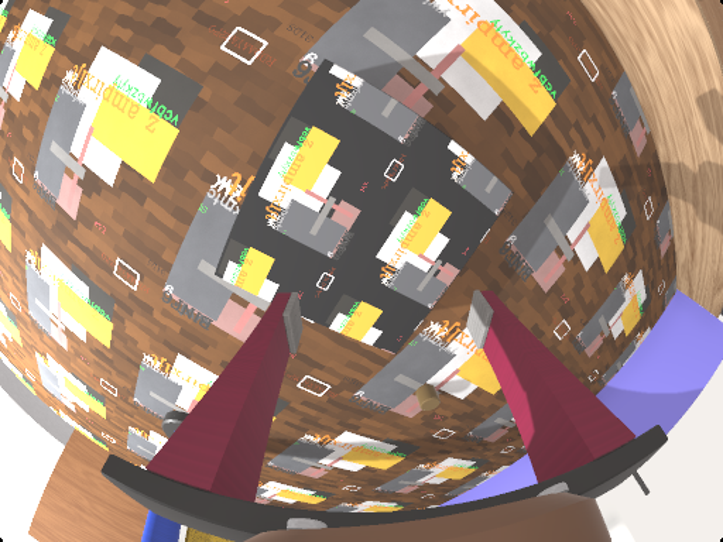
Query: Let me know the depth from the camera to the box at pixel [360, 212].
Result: approx. 16.8 centimetres
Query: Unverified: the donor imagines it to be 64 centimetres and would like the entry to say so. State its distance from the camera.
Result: approx. 16.8 centimetres
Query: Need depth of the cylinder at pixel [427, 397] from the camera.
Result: approx. 30.5 centimetres
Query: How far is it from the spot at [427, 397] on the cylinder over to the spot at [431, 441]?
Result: approx. 16.2 centimetres
